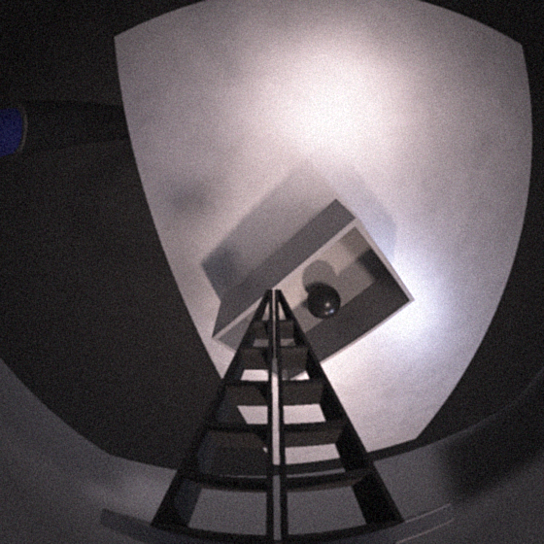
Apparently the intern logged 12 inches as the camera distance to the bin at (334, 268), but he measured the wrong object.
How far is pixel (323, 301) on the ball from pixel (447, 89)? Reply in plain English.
roughly 11.9 inches

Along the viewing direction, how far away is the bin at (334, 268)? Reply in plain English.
11.5 inches or so.

